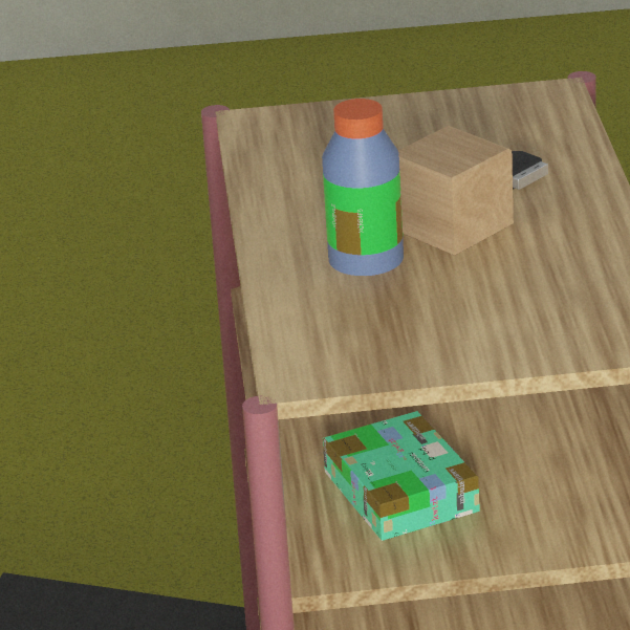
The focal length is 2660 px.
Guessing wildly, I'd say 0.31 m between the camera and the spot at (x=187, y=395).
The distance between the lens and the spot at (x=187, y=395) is 4.12 m.
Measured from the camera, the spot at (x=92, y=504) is 3.88 m away.
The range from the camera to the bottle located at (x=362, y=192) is 1.63 m.
